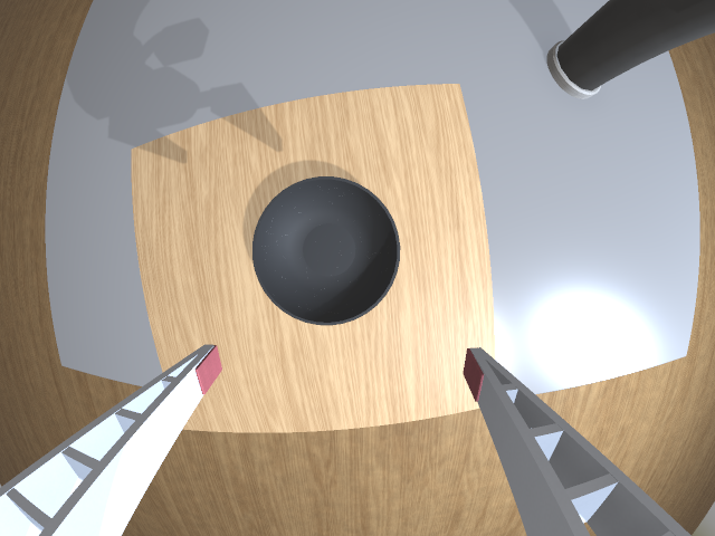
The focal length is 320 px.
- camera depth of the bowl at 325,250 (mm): 343
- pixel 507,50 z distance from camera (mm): 319
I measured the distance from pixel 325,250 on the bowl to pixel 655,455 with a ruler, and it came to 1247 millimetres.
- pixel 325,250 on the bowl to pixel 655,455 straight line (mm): 1247
